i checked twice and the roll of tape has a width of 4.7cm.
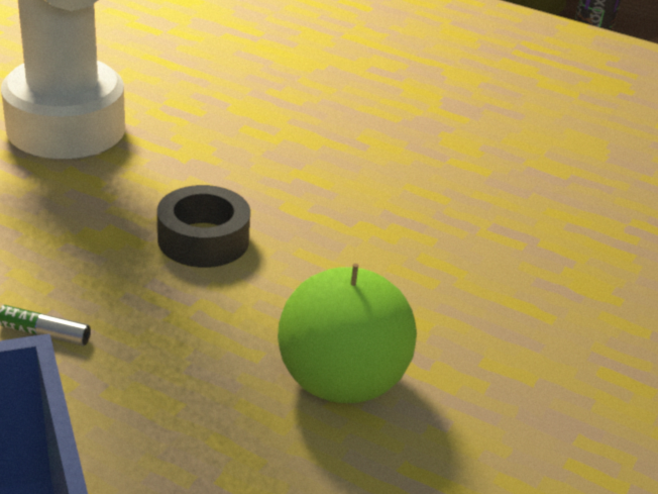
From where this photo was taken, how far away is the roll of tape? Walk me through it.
True span ≈ 4.7 cm (as stated)
Opposite edges: (157, 226), (249, 226)
Apparent span = 249 - 157 = 92 px
Focal length ≈ 1130 px
Depth = focal length × true span / apparent span = 1130 × 4.7 / 92 = 57.7 cm
